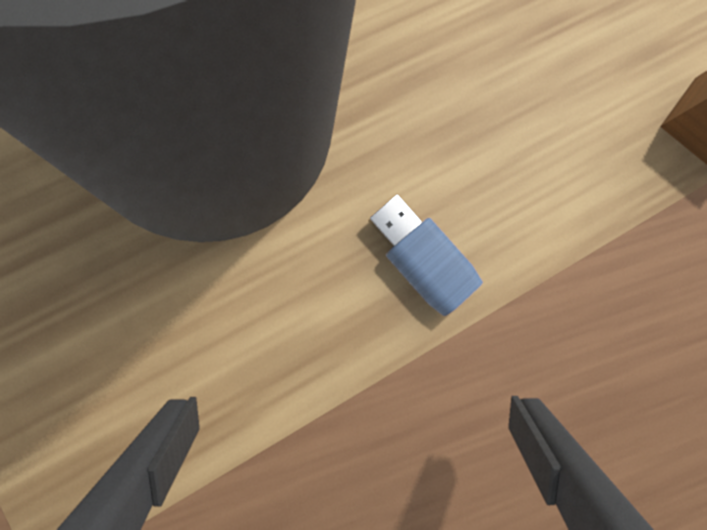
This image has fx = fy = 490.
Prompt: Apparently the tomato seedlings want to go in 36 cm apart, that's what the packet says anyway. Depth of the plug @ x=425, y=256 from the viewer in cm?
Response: 15.1

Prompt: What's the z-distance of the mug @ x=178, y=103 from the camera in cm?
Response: 6.9

